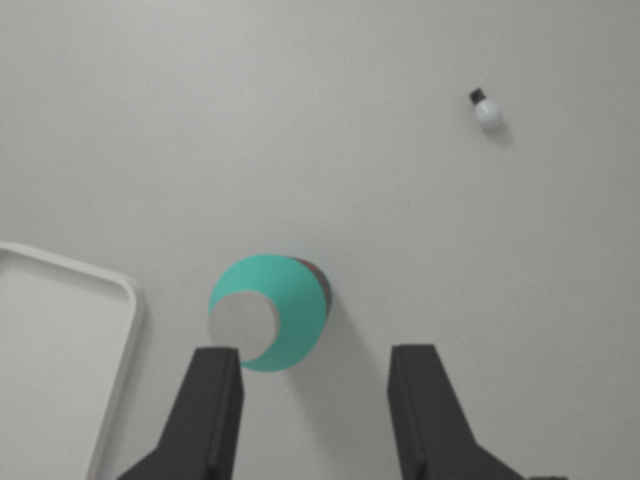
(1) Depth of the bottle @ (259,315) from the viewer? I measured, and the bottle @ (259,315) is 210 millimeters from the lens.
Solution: It's 210 millimeters away.
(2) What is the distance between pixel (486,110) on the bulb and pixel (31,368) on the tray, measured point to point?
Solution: I get 495 millimeters.
